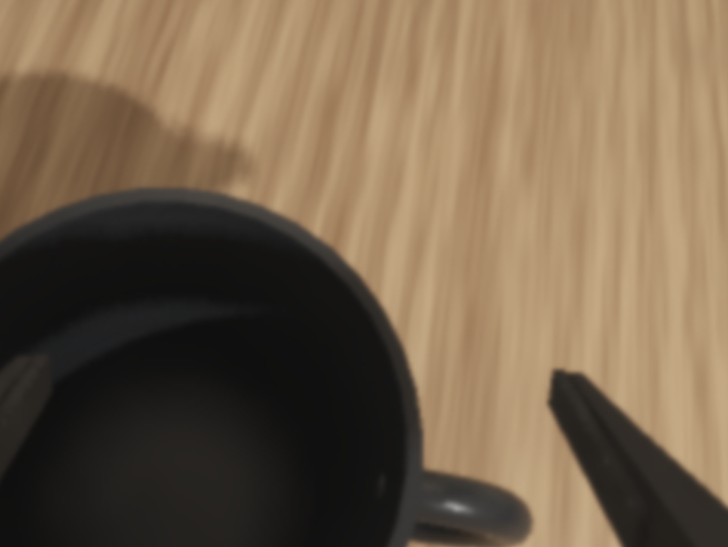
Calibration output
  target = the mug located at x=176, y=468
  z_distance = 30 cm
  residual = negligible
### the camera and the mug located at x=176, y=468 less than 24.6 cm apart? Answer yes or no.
no

